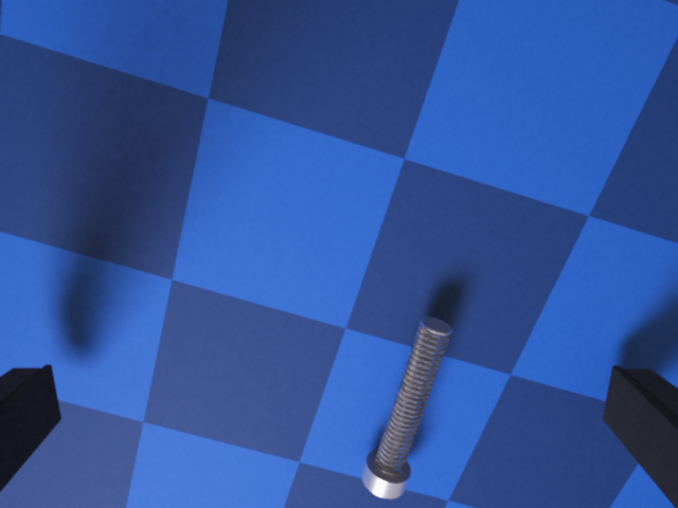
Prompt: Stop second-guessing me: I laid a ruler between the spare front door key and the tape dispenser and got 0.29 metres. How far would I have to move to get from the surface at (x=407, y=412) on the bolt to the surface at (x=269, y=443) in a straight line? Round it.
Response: 0.03 metres

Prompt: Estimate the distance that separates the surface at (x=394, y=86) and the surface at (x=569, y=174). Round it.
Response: 0.03 metres

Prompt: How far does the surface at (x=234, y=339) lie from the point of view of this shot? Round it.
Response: 0.1 metres

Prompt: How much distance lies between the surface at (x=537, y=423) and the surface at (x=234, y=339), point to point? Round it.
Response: 0.06 metres

